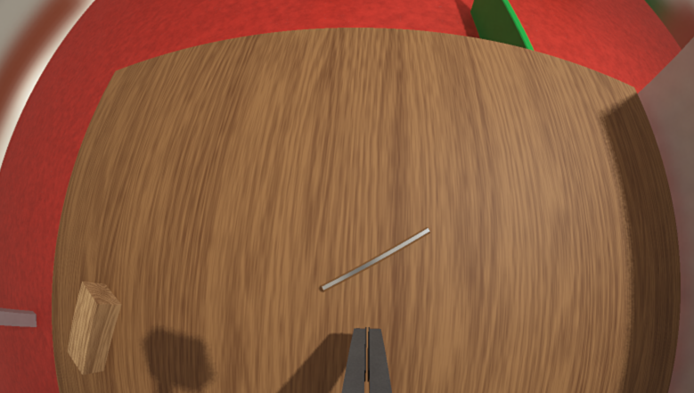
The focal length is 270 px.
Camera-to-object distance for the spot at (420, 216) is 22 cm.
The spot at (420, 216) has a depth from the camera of 22 cm.
